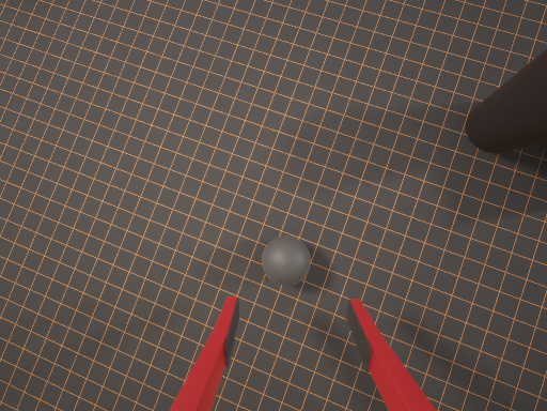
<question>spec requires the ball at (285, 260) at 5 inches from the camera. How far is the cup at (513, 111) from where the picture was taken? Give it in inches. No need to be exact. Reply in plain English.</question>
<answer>Roughly 6 inches from the viewpoint.</answer>
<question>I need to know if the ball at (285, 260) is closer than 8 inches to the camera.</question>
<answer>yes</answer>
